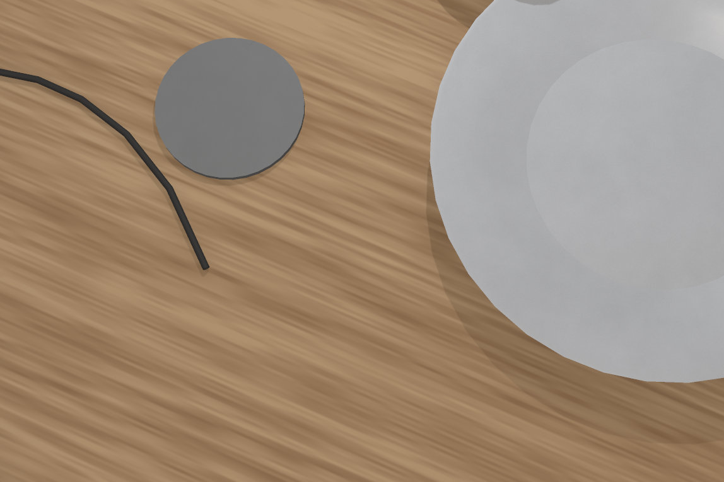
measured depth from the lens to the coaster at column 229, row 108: 30 inches
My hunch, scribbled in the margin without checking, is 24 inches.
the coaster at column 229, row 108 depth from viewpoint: 30 inches
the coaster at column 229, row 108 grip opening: 3 inches
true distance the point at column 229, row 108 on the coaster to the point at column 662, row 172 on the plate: 10 inches
